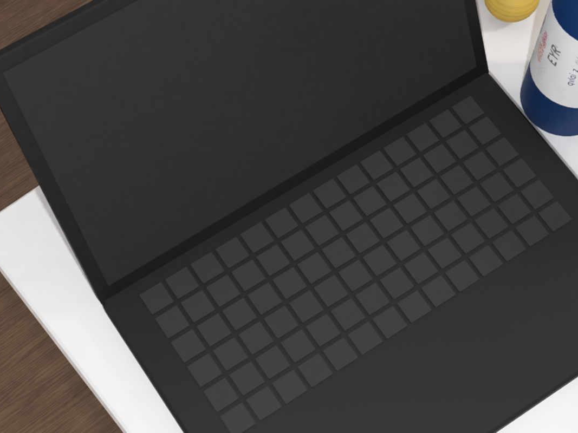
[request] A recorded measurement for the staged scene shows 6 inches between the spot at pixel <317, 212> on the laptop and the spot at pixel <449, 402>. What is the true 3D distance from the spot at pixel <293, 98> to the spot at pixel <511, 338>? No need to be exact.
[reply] 8 inches
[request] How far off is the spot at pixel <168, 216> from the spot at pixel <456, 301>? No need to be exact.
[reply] 8 inches
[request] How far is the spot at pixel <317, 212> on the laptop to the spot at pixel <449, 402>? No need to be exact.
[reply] 6 inches
